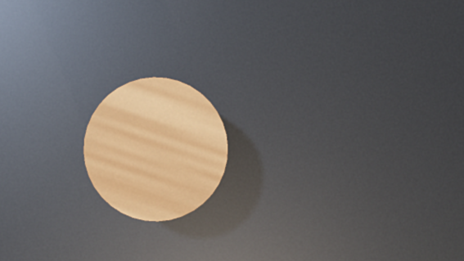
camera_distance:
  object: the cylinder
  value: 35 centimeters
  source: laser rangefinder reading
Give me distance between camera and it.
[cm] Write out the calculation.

Depth ~ 35.0 cm (given)
Answer: 35.0 cm
